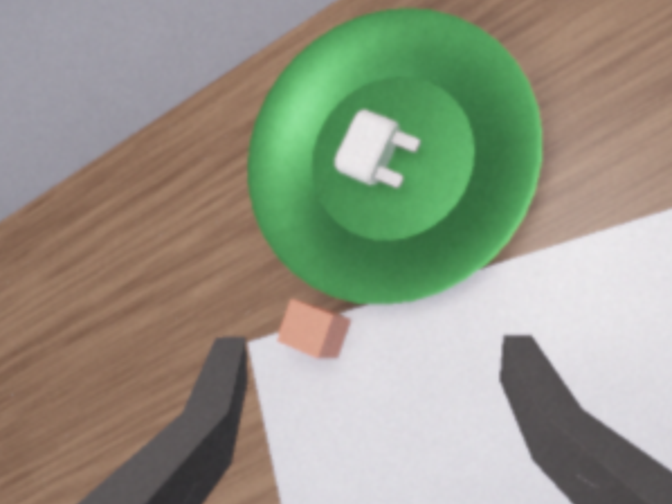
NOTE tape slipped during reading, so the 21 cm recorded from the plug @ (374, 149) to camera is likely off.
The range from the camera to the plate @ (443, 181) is 39 cm.
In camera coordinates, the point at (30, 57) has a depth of 166 cm.
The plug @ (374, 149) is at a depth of 39 cm.
